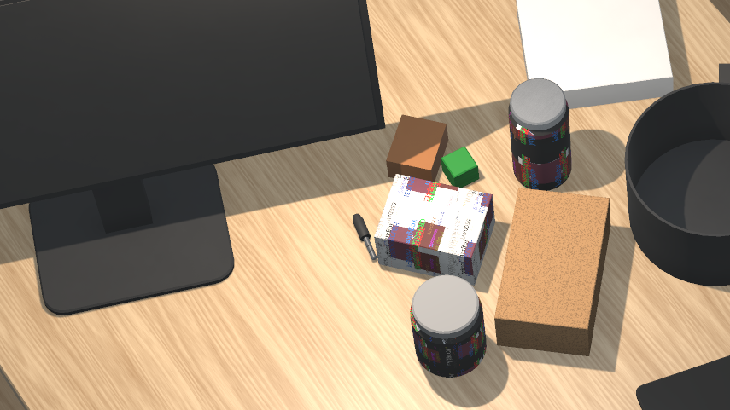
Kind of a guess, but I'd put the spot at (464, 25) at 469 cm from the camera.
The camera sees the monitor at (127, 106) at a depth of 323 cm.
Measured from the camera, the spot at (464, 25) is 358 cm away.
